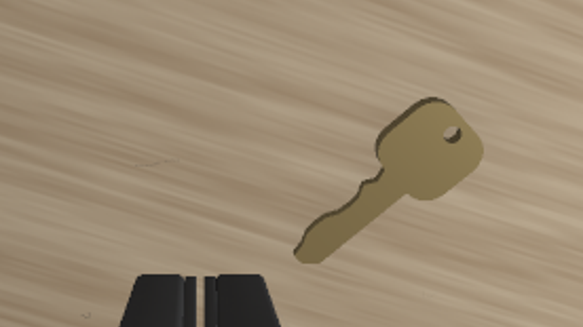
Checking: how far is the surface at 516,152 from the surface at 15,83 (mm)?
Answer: It's about 111 millimeters.
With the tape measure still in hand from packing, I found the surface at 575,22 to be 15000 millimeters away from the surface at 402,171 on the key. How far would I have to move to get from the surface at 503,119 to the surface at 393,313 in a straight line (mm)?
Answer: Somewhere around 53 millimeters.
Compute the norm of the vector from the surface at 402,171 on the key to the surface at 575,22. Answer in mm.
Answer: It looks closer to 49 millimeters, so I'd double-check that 15000 millimeters.
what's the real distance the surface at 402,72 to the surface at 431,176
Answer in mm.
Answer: I get 24 millimeters.
